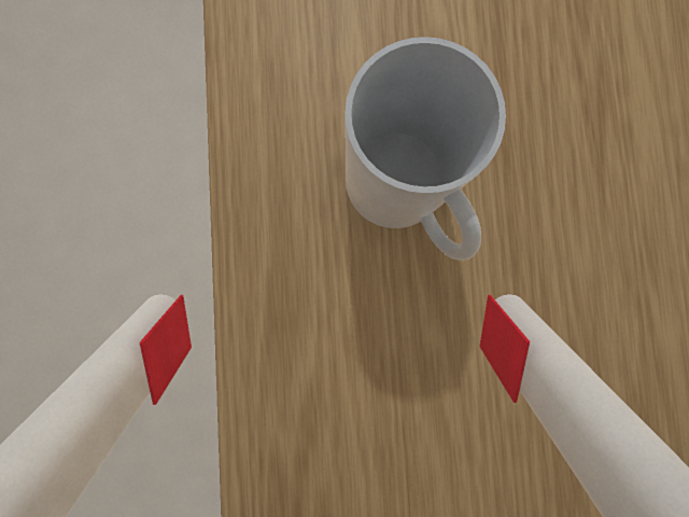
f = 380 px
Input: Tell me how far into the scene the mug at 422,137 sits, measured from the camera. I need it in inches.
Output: ~11.2 inches
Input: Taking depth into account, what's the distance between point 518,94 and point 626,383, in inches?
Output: ~9.3 inches
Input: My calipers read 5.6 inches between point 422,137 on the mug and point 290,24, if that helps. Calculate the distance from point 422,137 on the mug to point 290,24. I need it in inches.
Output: 5.6 inches
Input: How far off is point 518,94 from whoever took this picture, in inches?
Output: ~11.8 inches
